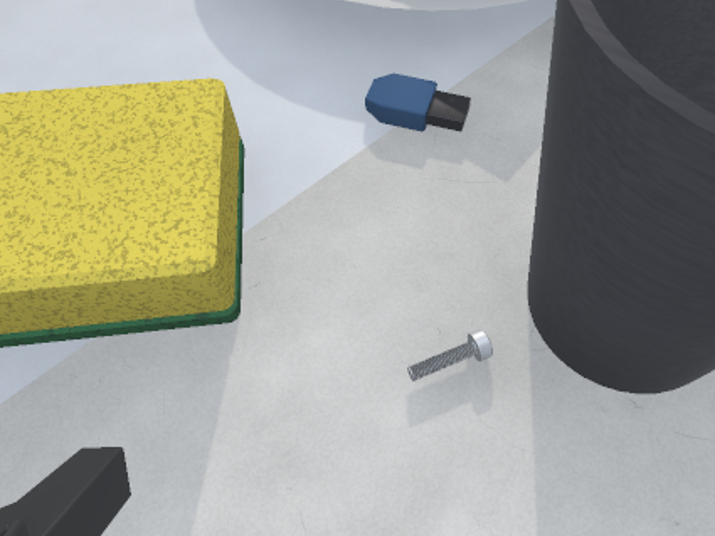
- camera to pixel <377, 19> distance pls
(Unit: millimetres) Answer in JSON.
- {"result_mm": 229}
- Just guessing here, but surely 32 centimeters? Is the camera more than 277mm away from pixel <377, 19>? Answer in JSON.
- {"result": false}
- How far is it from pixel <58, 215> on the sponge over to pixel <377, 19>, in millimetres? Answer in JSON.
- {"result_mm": 138}
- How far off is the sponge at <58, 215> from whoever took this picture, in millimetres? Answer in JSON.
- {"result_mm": 151}
